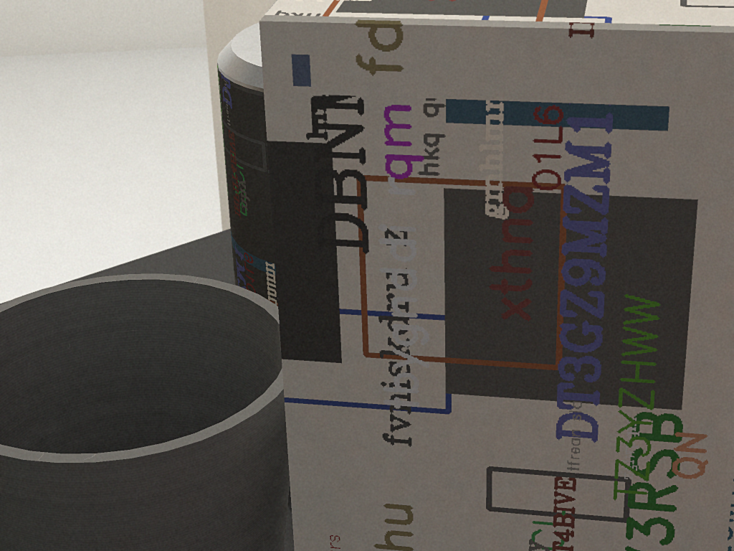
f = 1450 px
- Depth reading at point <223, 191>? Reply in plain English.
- The distance from the camera to point <223, 191> is 240 cm.
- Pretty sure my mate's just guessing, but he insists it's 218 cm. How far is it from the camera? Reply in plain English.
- The depth of point <223, 191> is 240 cm.
